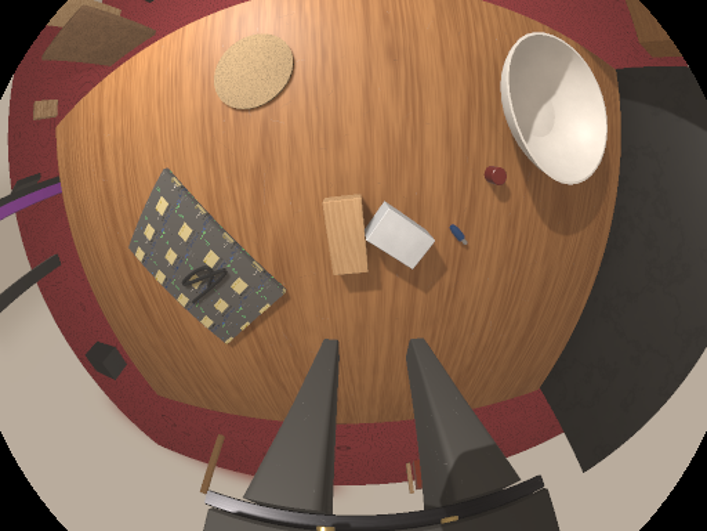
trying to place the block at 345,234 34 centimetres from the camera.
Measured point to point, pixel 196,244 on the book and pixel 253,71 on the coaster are 23 centimetres apart.
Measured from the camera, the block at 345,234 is 25 centimetres away.
